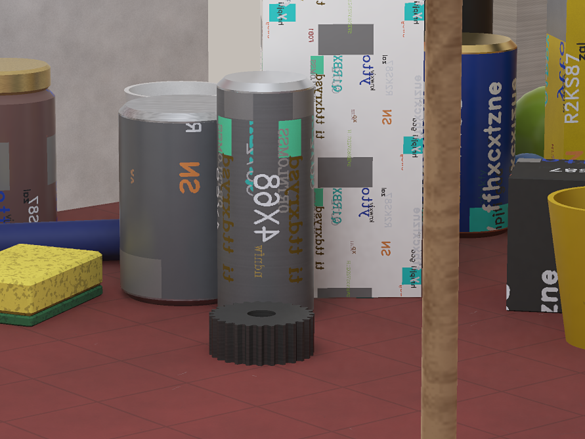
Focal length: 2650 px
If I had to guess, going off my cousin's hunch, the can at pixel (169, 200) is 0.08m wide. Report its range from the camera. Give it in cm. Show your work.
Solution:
Physical span ≈ 5.8 cm
Edge pixels: (119, 201), (216, 200)
Span in the image = √((216 - 119)² + (201 - 200)²) = 97 px
Distance = focal length · physical span / span in the image = 2650 · 5.8 / 97 = 158.5 cm
